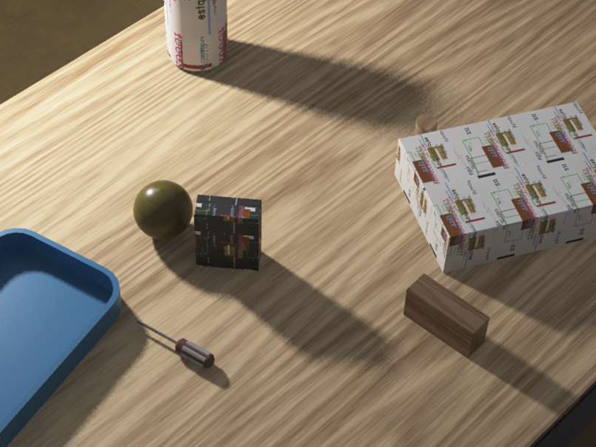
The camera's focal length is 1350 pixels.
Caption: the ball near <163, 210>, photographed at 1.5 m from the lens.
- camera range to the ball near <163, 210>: 1.5 m
